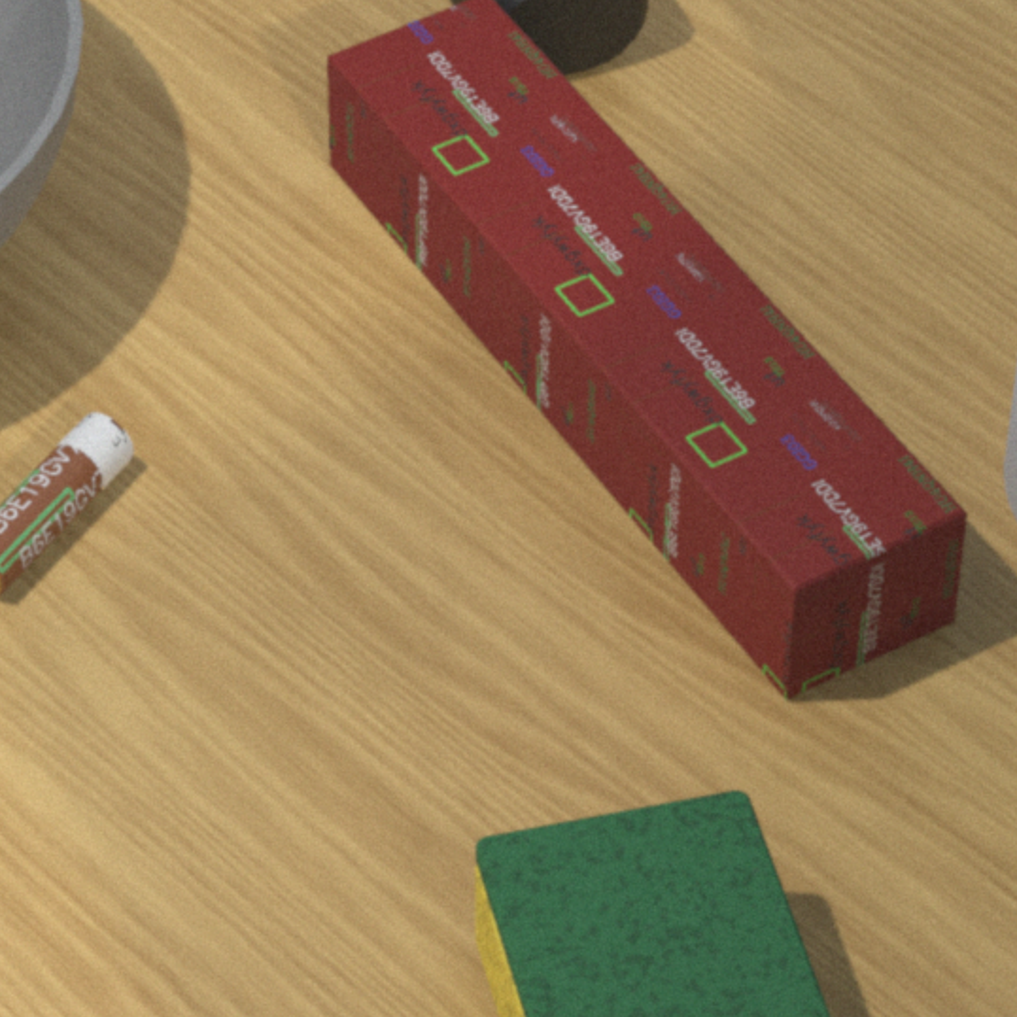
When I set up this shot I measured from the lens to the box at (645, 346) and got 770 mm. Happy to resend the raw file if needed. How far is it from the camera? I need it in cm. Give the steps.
Depth: about 77.0 cm (as stated)
So the depth is 77.0 cm.
